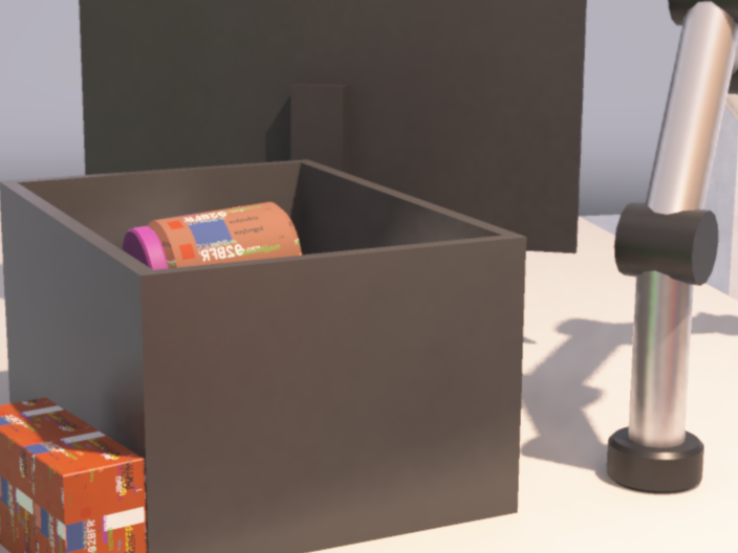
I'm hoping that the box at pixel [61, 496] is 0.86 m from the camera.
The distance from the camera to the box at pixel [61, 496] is 1.03 m.
